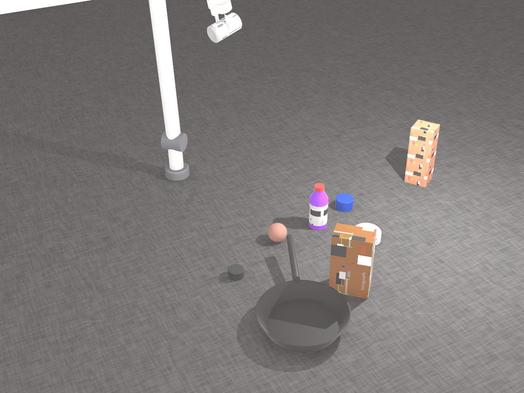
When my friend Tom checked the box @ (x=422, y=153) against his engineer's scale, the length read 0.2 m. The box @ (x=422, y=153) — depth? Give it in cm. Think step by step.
Real size ≈ 20.0 cm (from the question)
Opposite edges: (416, 185), (426, 121)
Apparent size = √((426 - 416)² + (185 - 121)²) = 65 px
Focal length ≈ 680 px
Depth = focal length · real size / apparent size = 680 · 20.0 / 65 = 209.2 cm
